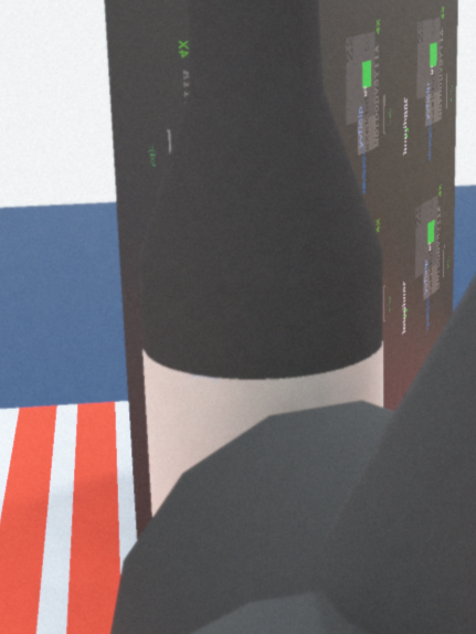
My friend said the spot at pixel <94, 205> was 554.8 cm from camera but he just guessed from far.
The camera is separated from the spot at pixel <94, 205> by 487.8 cm.
